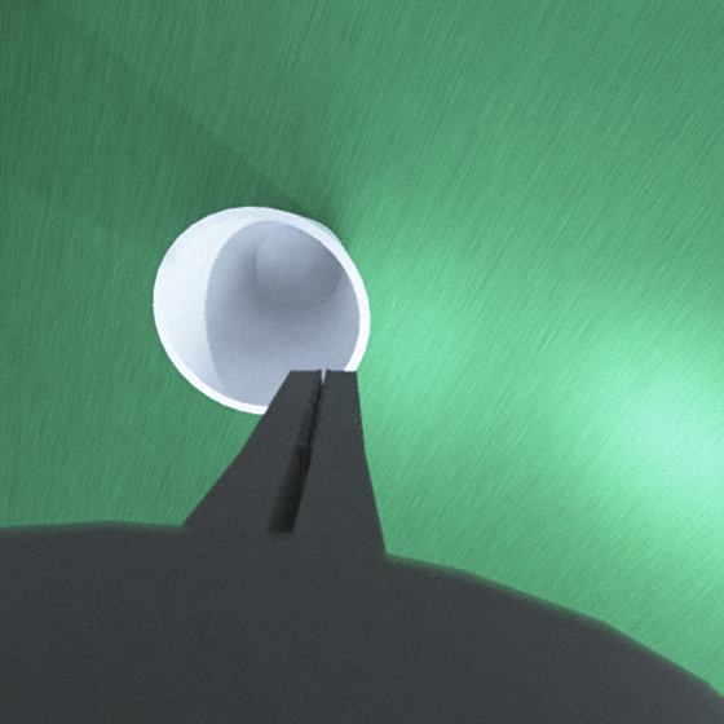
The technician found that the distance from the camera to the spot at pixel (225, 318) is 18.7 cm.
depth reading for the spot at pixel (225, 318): 18.7 cm
